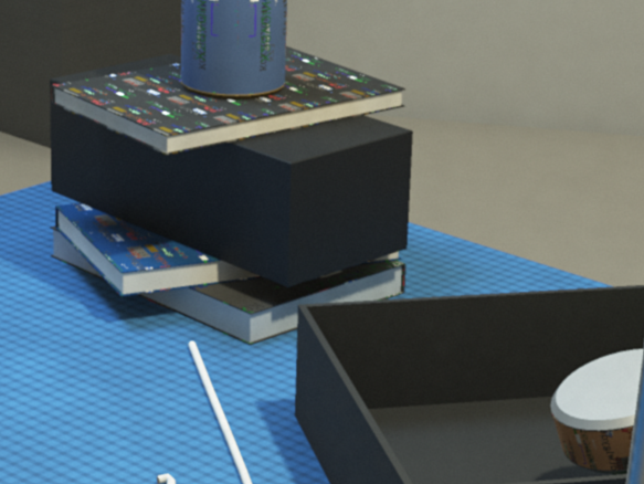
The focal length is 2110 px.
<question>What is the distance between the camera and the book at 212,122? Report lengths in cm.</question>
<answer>About 141.8 cm</answer>
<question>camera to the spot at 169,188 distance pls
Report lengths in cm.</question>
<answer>About 148.2 cm</answer>
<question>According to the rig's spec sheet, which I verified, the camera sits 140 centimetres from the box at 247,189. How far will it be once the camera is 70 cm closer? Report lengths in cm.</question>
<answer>70 cm</answer>
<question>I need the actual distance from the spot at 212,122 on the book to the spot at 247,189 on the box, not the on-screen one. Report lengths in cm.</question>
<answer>About 5 cm</answer>
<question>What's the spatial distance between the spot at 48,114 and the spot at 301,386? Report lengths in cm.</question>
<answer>About 279 cm</answer>
